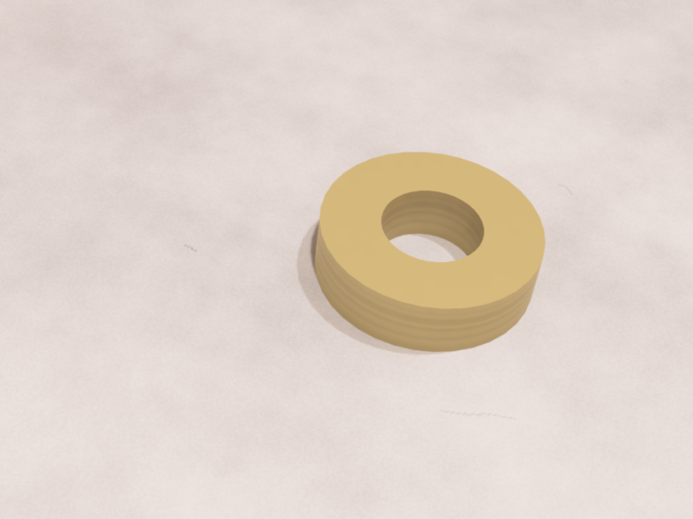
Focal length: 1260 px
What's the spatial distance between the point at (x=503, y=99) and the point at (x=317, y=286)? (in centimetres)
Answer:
12.3 cm.
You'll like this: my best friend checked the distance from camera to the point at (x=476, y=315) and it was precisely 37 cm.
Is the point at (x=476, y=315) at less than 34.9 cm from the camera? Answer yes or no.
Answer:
No.
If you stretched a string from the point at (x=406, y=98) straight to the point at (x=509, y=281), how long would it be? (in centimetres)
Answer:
11.5 cm.
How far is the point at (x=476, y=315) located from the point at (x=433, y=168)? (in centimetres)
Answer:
6.1 cm.
